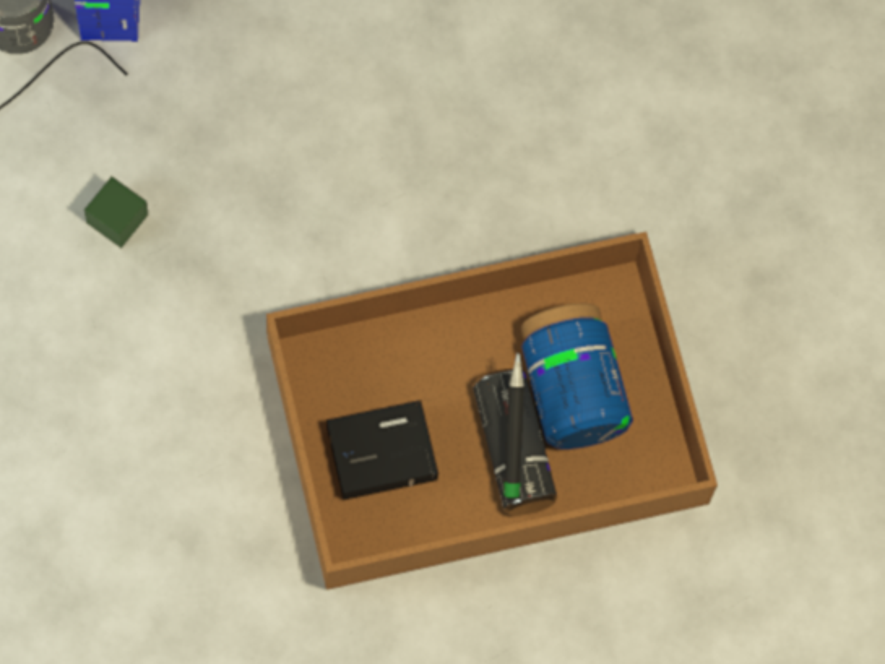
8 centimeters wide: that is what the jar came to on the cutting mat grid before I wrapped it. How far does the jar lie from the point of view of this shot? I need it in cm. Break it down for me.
Real size = 8.0 cm, as given
Edges: (533, 387), (618, 364)
Apparent size = √((618 − 533)² + (387 − 364)²) = 88 px
Focal length ≈ 3470 px
Depth = focal length × real size ÷ apparent size = 3470 × 8.0 ÷ 88 = 315.5 cm
